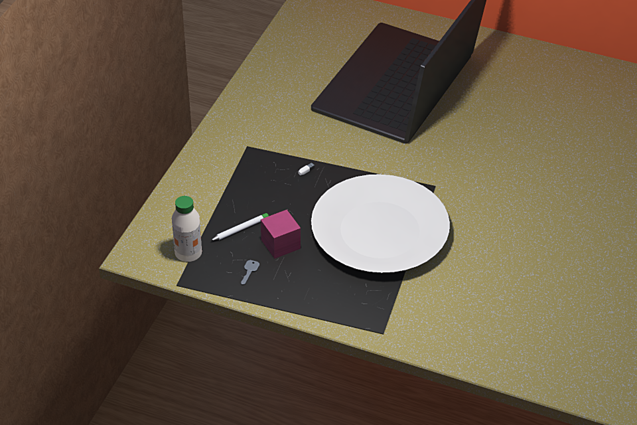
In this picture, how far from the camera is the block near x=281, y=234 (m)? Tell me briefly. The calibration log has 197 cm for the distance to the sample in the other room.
Roughly 2.37 metres.

